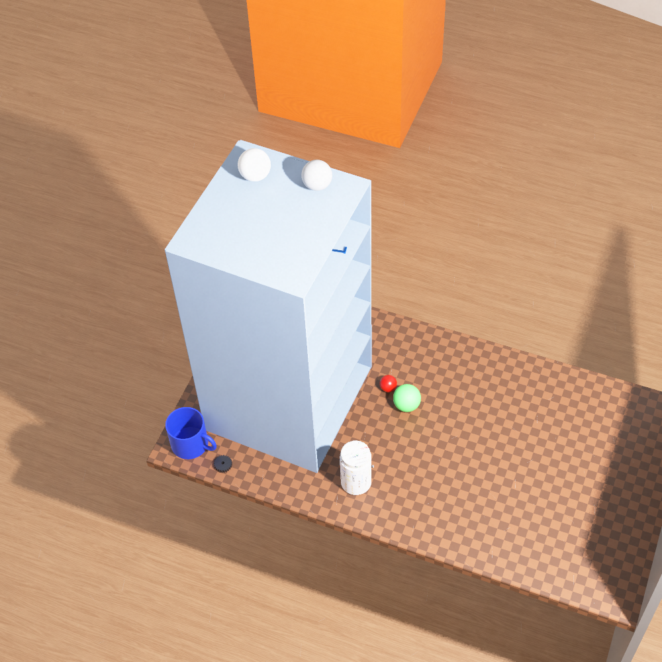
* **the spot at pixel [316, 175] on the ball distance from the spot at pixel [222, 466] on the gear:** 0.81 m
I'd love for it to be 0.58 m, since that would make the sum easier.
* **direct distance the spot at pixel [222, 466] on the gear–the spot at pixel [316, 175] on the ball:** 0.81 m
